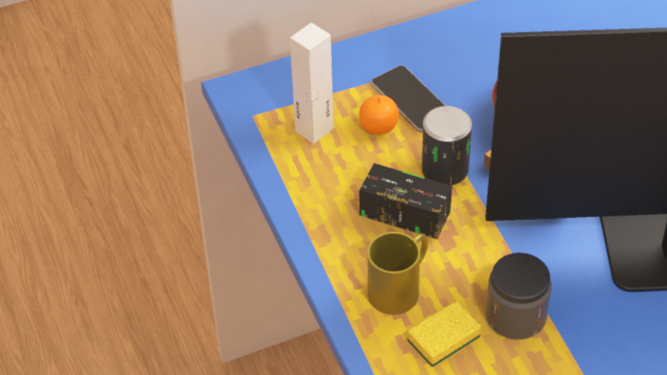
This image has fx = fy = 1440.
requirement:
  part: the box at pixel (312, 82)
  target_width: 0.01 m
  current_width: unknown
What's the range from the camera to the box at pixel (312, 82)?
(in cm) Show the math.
Physical span ≈ 6.0 cm
Endpoints: (293, 84), (332, 81)
Span in pixels = sqrt((332 - 293)^2 + (84 - 81)^2) = 39 px
Distance from the camera = focal length * physical span / span in pixels = 1440 * 6.0 / 39 = 221.5 cm
